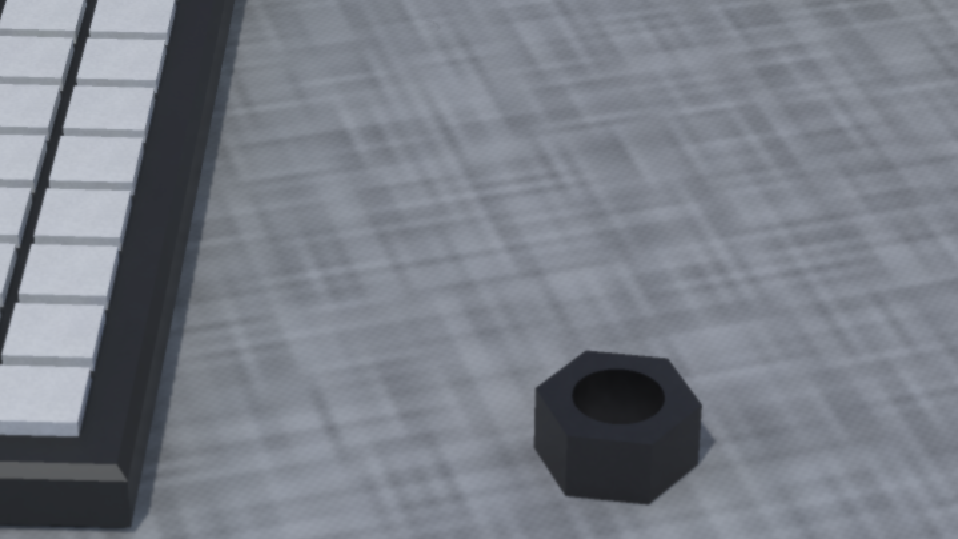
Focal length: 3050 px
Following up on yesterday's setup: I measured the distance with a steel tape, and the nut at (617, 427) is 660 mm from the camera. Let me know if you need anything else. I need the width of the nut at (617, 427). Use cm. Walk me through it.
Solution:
Depth = 66.0 cm (your figure)
Edge pixels: (535, 419), (698, 435)
Size in the image = √((698 − 535)² + (435 − 419)²) = 164 px
True size = depth × size in the image ÷ focal length = 66.0 × 164 ÷ 3050 = 3.5 cm
